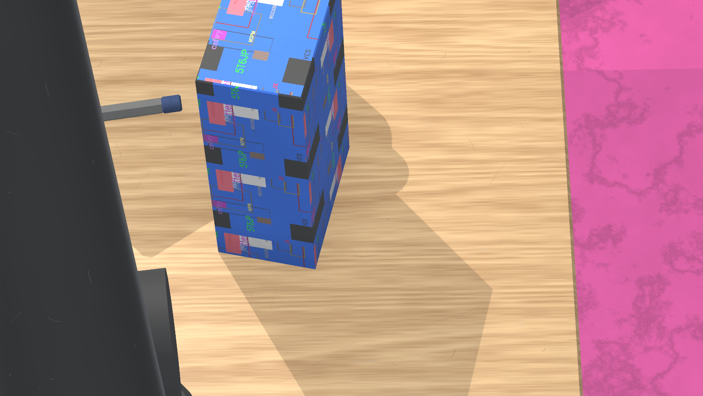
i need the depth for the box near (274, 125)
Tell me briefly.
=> About 1.393 m from the camera.
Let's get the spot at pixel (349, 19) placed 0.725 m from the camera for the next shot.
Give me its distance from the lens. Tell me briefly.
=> I'd estimate 1.608 m.
